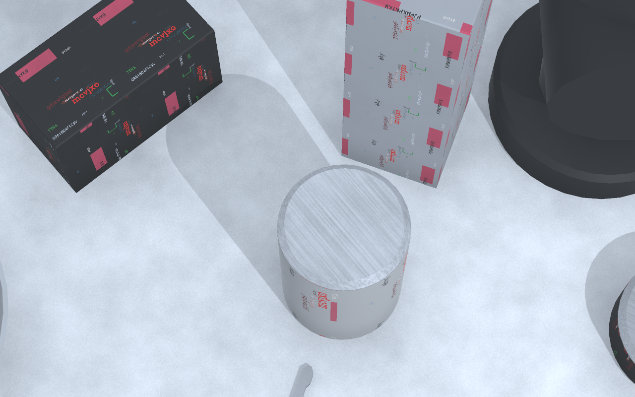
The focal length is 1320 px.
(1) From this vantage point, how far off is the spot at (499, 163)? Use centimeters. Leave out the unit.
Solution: 85.7
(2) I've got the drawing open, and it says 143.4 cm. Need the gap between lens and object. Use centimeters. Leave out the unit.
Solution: 143.4
